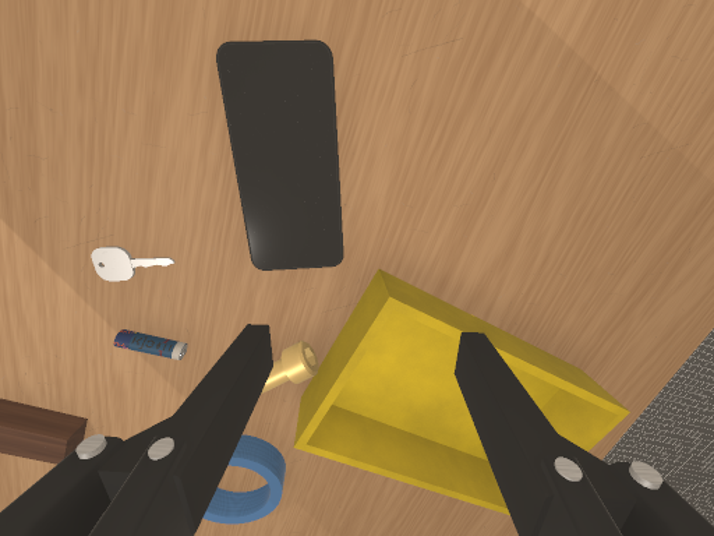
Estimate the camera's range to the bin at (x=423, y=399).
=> Roughly 28.8 cm.
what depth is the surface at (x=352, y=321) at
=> Roughly 23.9 cm.
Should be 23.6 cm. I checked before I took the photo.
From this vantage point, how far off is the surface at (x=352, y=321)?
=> 23.6 cm.
